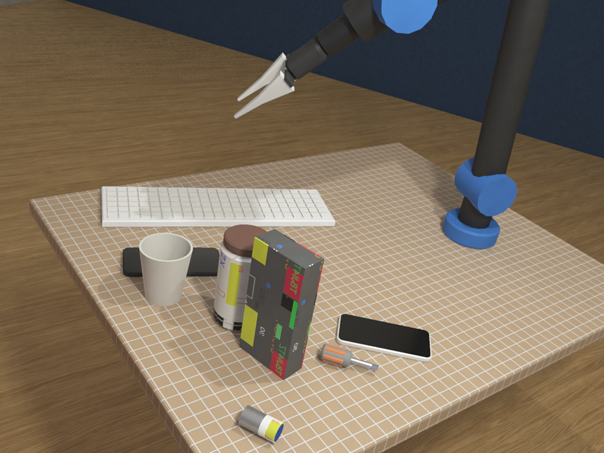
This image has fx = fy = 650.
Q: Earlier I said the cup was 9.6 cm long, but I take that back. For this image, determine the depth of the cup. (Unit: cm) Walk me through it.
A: Real size ≈ 11.0 cm
Edges: (165, 233), (165, 305)
Size in the image = 305 - 233 = 72 px
Distance = focal length × real size / size in the image = 650 × 11.0 / 72 = 99.3 cm
